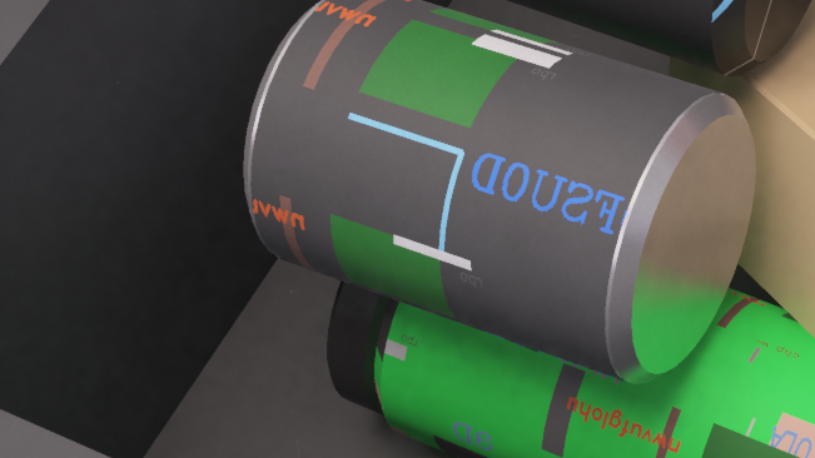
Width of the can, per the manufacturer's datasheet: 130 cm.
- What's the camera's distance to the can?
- The camera is 63.2 cm from the can.
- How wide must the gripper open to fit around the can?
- Roughly 7.2 cm. The 130 cm figure must have the wrong number or unit.
